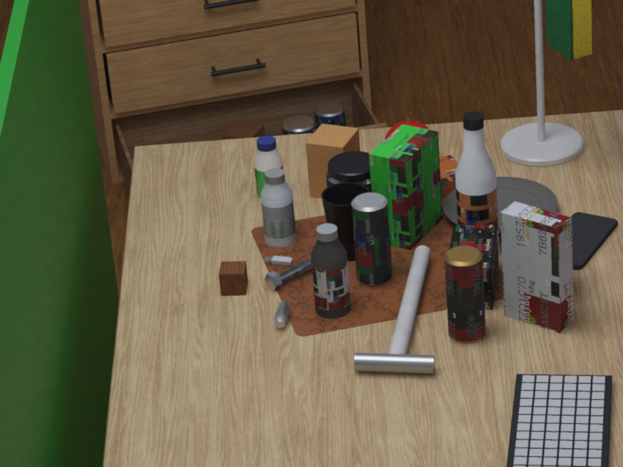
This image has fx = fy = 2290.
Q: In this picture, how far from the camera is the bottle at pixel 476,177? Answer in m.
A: 3.3
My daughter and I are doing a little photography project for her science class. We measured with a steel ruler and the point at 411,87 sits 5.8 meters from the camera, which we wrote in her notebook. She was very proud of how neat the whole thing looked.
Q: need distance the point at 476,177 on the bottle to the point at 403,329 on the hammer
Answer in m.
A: 0.3
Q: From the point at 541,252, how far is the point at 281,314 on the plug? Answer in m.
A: 0.4
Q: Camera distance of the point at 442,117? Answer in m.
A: 5.6
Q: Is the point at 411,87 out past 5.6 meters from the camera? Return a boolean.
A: True
